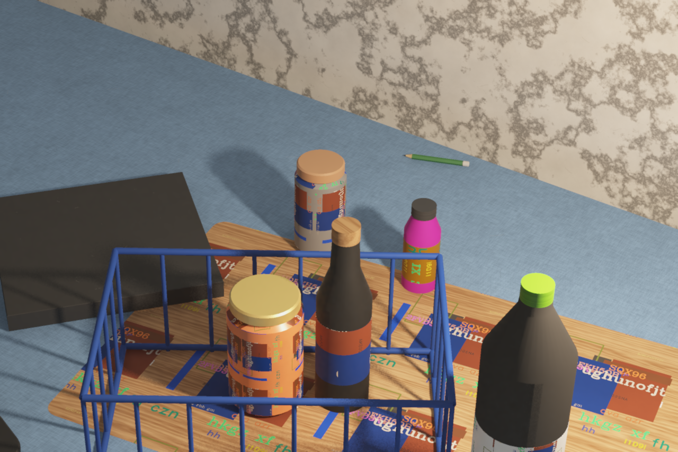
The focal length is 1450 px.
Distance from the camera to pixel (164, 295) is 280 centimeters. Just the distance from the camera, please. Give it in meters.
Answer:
I'll go with the given 2.8 metres.
